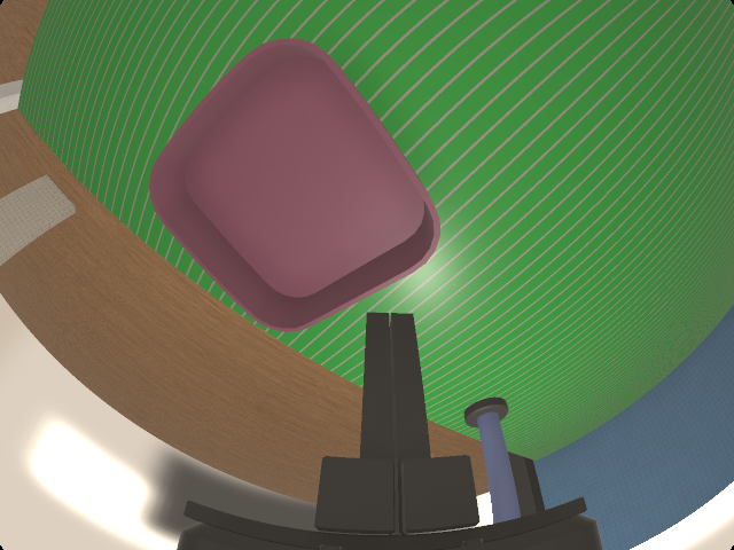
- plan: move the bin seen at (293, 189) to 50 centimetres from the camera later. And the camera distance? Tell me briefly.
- The distance between the lens and the bin seen at (293, 189) is 27.2 centimetres.
